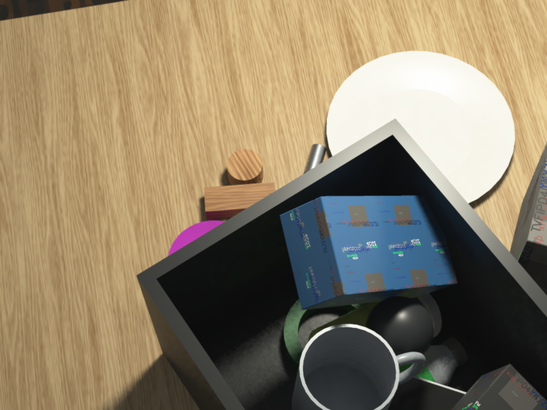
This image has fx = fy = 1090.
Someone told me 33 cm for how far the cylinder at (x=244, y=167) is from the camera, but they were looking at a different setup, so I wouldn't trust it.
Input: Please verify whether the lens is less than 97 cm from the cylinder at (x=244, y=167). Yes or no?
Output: No
